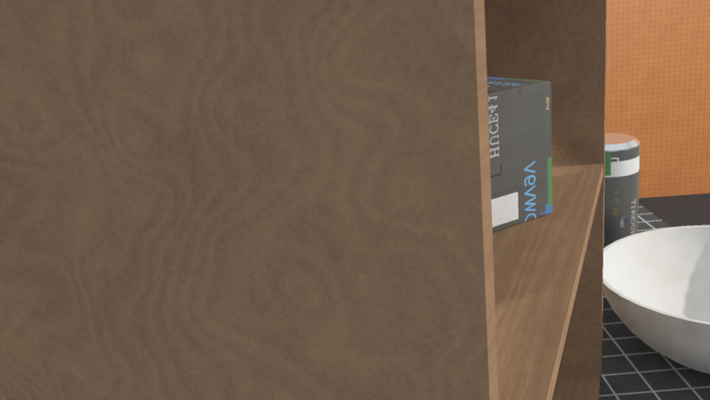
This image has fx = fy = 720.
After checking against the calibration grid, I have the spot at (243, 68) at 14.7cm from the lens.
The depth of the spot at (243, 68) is 14.7cm.
